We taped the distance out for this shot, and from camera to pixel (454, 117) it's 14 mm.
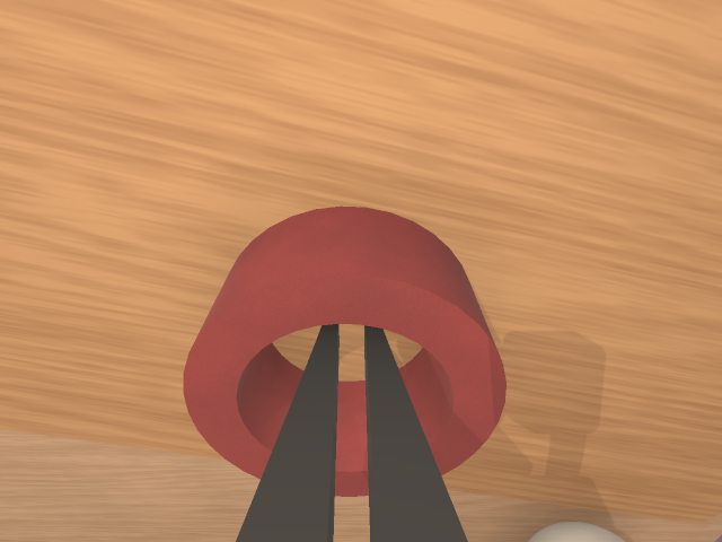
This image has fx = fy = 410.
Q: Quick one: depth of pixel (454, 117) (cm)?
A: I think there's been a mix-up: it looks like 14 cm, not 14 mm.
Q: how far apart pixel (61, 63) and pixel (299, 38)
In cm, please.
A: Around 7.6 cm.
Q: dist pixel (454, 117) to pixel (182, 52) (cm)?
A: About 9 cm.
